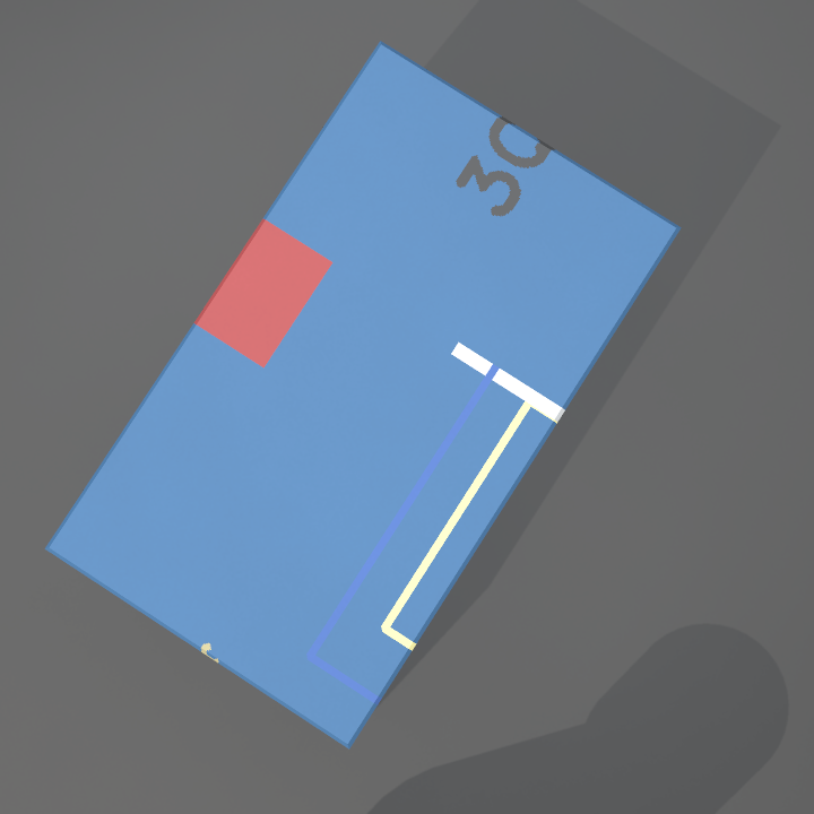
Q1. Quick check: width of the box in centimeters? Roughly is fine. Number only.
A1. 7

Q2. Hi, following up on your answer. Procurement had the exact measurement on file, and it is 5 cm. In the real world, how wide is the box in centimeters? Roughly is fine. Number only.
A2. 5

